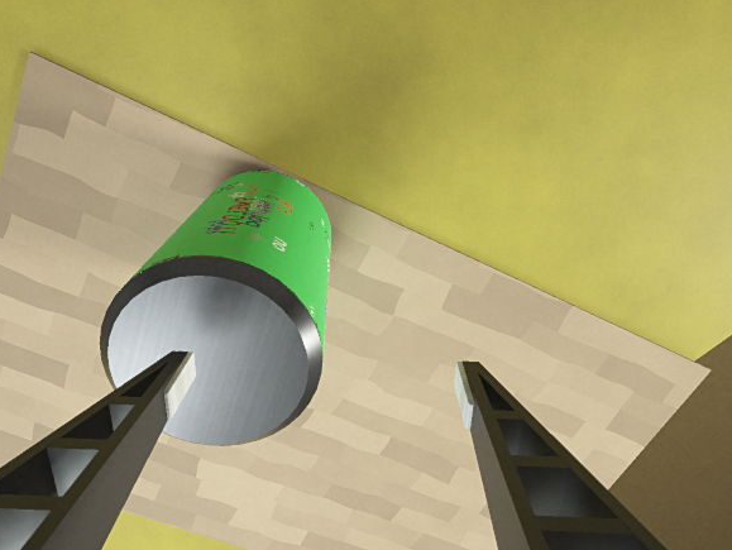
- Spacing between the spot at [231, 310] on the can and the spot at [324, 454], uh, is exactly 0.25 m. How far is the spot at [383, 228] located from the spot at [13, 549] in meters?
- 0.25 m
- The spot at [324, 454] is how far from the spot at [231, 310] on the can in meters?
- 0.25 m
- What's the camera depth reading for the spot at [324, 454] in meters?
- 0.39 m
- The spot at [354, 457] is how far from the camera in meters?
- 0.4 m
